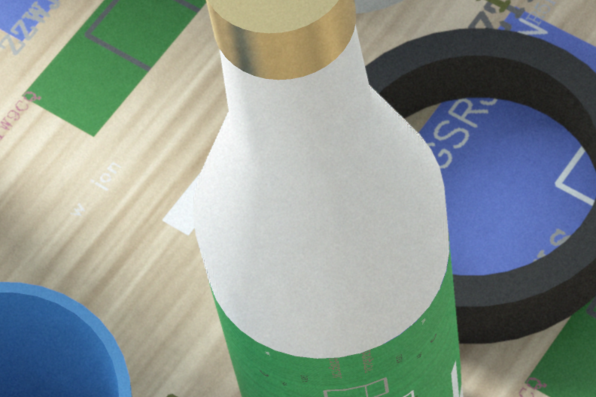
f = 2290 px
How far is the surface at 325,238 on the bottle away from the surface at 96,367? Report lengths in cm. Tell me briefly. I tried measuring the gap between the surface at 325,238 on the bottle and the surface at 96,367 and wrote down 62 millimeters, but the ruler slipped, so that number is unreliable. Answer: Around 10.1 centimetres, point to point.
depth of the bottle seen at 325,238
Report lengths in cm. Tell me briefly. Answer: 51.3 centimetres.
